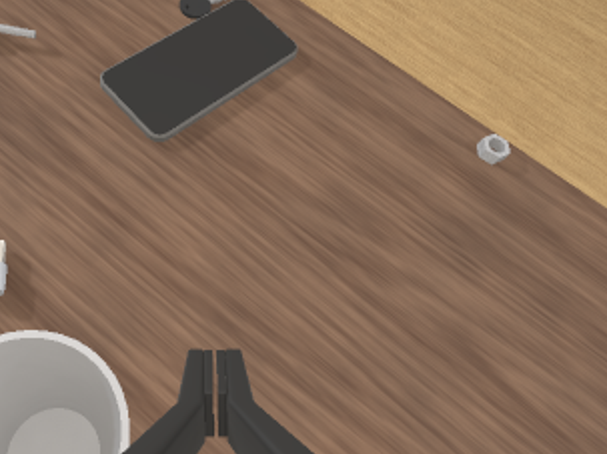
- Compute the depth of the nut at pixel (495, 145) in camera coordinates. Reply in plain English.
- About 46 cm.
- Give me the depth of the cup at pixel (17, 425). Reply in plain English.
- Around 27 cm.
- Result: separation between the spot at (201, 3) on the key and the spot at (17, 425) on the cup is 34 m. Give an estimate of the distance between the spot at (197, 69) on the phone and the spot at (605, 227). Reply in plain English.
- Approximately 33 cm.
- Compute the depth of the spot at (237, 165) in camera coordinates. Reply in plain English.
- It's 39 cm away.
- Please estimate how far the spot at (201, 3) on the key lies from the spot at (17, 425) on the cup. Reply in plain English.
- I think there's been a mix-up: it looks like 34 cm, not 34 m.
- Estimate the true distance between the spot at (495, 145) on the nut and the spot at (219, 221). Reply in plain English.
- 23 cm
